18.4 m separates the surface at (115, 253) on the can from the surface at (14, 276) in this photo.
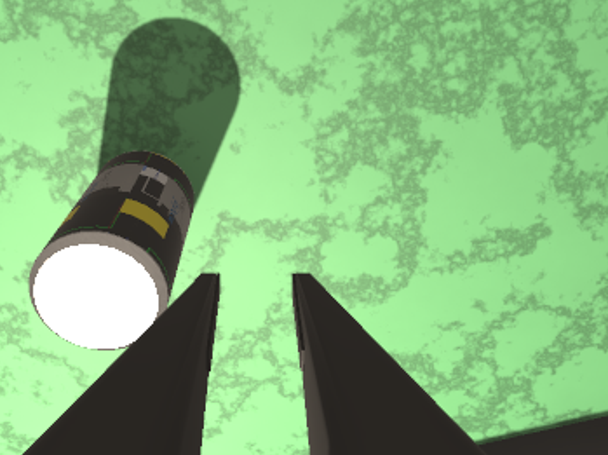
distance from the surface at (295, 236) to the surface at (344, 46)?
~13 centimeters
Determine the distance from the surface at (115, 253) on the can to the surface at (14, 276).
I think there's been a mix-up: it looks like 18.4 centimeters, not 18.4 m.
